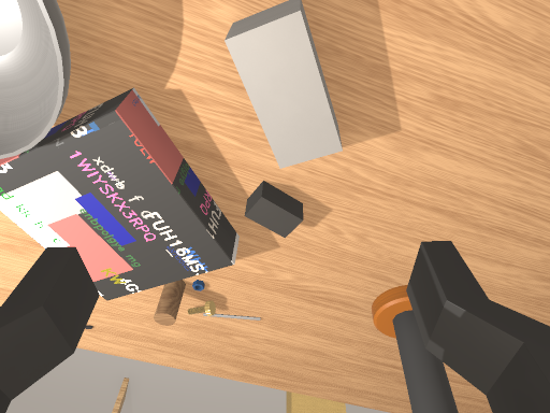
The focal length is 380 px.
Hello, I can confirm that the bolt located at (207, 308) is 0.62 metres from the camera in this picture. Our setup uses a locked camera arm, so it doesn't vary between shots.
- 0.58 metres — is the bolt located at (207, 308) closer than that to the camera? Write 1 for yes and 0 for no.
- 0
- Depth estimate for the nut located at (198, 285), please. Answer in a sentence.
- The depth at the nut located at (198, 285) is 0.612 metres.
